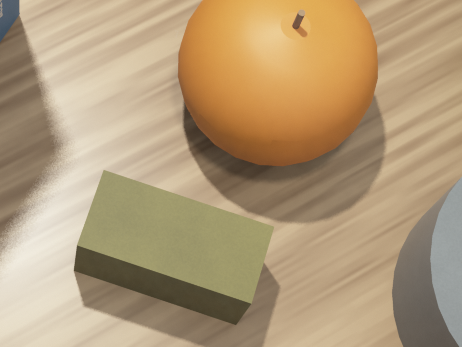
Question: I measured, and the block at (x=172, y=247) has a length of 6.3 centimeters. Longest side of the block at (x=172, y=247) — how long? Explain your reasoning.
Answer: Physical size: about 6.3 cm (as stated)
There's nothing to calculate: the length is 6.3 cm.
